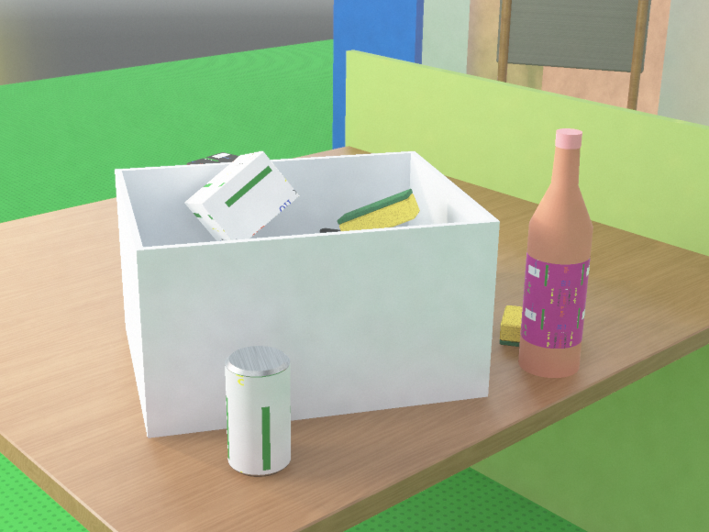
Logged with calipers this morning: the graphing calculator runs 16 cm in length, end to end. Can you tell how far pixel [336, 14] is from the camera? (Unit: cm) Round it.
374 cm, roughly.
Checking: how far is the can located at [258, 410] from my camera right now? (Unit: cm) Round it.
Its depth is about 110 cm.
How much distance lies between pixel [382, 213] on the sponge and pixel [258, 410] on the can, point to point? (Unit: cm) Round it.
Just about 33 cm.
